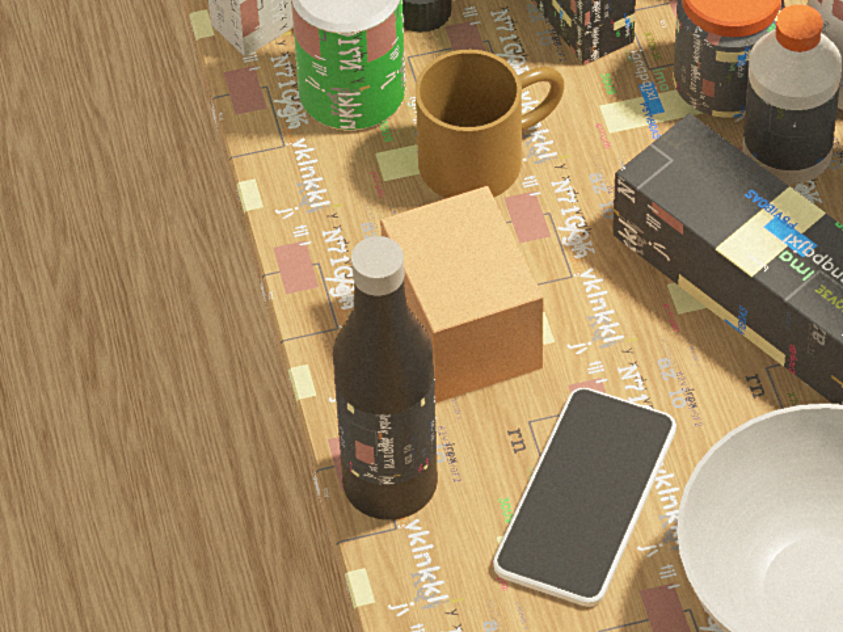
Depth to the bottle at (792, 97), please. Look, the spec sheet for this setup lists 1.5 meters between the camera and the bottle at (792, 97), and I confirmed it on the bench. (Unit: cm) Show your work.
Distance from the camera ≈ 150.0 cm (your figure)
No estimate is needed, so the answer is 150.0 cm.
